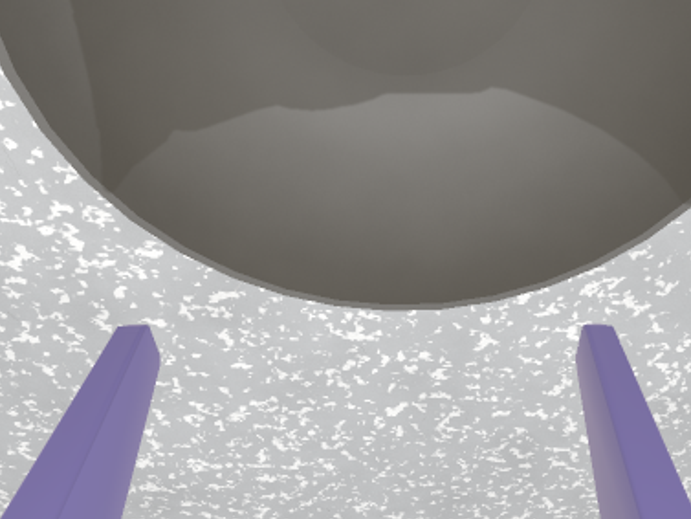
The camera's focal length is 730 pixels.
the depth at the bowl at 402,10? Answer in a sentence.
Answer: In camera coordinates, the bowl at 402,10 has a depth of 21.7 centimeters.
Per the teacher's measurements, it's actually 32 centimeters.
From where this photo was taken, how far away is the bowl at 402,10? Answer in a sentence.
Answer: Seen from the camera, the bowl at 402,10 lies at a depth of 32 centimeters.
